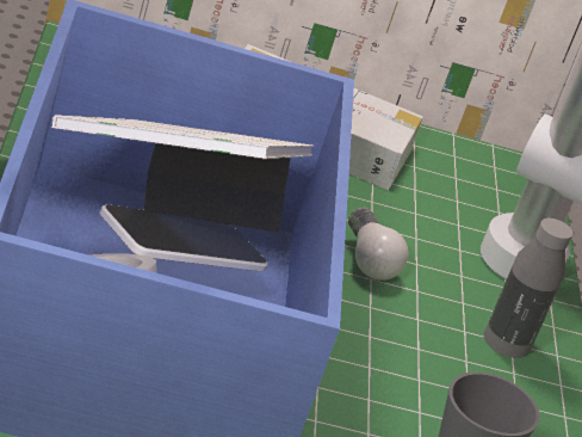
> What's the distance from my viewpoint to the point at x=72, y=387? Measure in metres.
1.31 m.
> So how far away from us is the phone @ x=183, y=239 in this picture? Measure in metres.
1.46 m.
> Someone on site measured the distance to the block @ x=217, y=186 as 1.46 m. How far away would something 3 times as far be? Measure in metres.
4.38 m.
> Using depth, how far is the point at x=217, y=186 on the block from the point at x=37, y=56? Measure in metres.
0.43 m.
